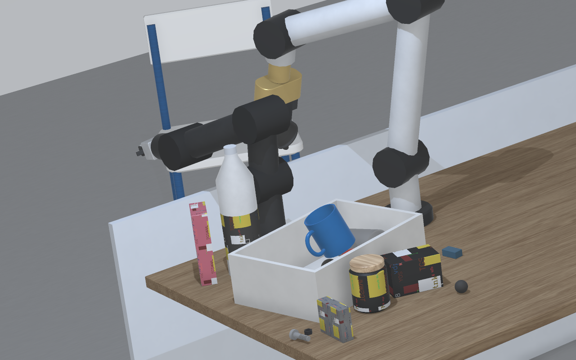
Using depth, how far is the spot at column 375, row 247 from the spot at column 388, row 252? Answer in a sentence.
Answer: The direct distance between the spot at column 375, row 247 and the spot at column 388, row 252 works out to 0.05 metres.
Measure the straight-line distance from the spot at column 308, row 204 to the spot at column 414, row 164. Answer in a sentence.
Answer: In the real scene, the spot at column 308, row 204 and the spot at column 414, row 164 are separated by 0.43 metres, point to point.
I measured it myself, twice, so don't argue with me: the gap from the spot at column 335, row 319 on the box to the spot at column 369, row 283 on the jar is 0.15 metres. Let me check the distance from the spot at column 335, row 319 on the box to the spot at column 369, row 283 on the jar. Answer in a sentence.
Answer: A string stretched from the spot at column 335, row 319 on the box to the spot at column 369, row 283 on the jar would measure 0.15 metres.
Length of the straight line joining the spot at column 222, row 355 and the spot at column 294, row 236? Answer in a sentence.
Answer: The distance from the spot at column 222, row 355 to the spot at column 294, row 236 is 0.57 metres.
